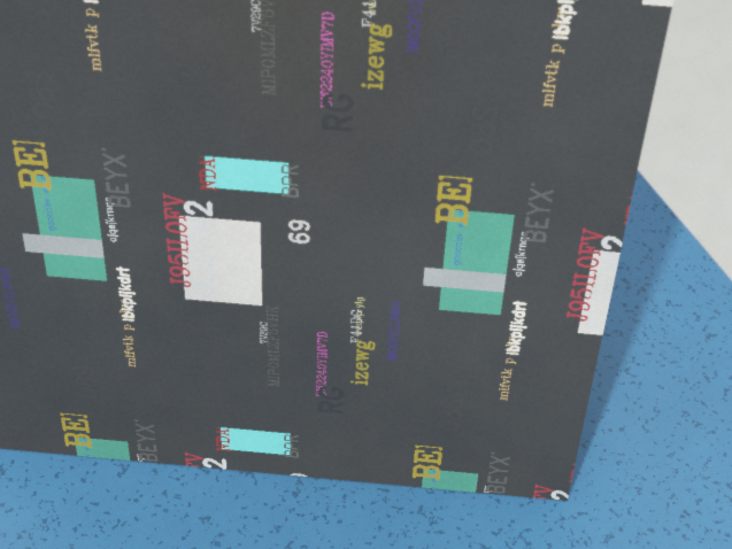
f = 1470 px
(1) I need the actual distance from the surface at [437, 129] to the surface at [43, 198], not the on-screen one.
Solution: 8.2 cm
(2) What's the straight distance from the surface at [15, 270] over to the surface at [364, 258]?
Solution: 7.5 cm
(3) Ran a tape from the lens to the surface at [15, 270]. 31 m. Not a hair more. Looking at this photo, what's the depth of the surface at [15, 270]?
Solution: It looks closer to 31 cm, so I'd double-check that 31 m.
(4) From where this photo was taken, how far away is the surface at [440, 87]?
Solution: 26.5 cm
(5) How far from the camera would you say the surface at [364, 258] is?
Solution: 29.8 cm
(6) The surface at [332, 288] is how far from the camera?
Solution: 30.5 cm
